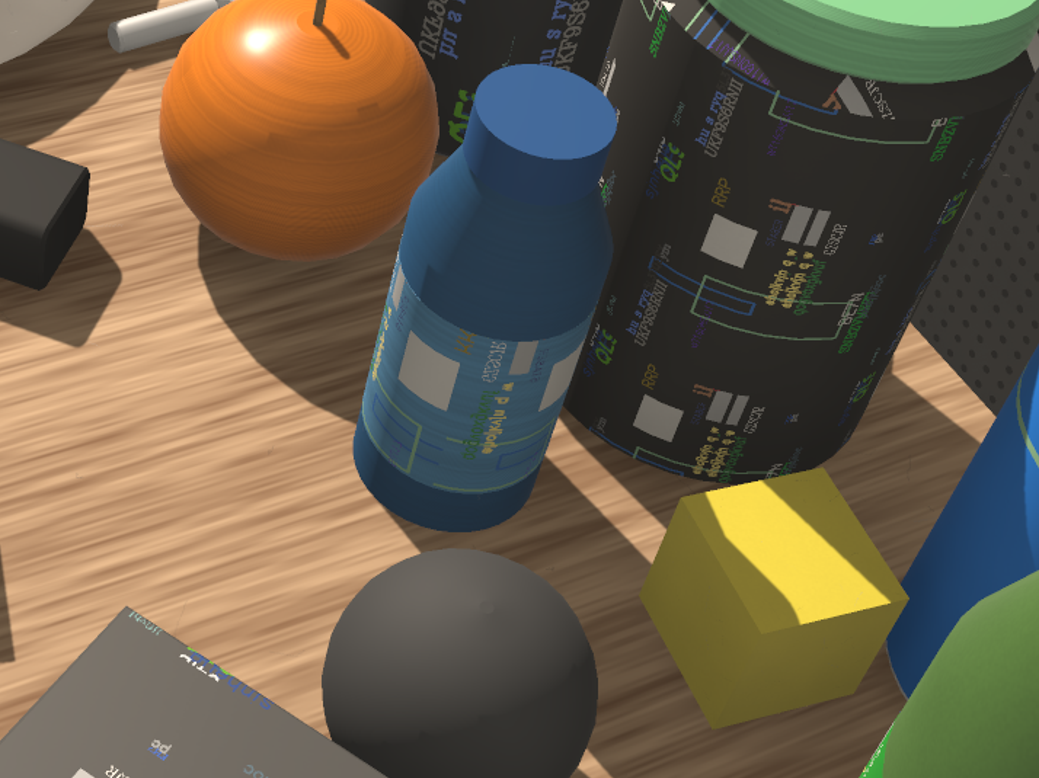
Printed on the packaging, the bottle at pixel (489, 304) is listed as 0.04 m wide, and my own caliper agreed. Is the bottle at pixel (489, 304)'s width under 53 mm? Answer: yes
